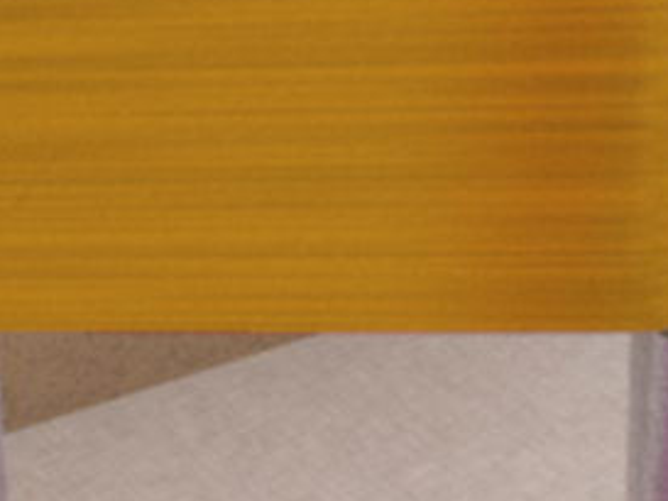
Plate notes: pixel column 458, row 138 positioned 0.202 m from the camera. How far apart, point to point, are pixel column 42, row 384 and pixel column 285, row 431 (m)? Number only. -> 0.097
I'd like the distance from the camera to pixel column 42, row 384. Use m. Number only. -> 0.72
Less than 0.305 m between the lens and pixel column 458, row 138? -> Yes
